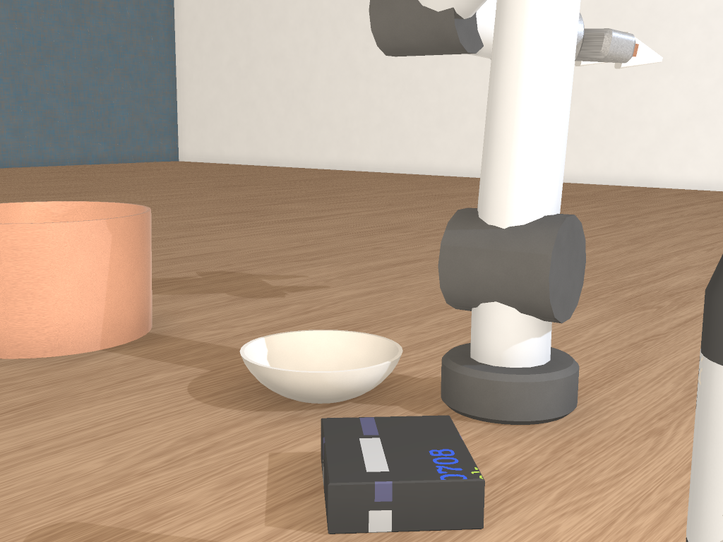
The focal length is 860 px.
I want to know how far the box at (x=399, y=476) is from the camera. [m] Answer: 0.43
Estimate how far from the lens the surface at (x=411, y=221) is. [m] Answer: 1.73
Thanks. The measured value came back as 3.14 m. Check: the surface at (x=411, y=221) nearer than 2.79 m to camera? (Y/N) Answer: N
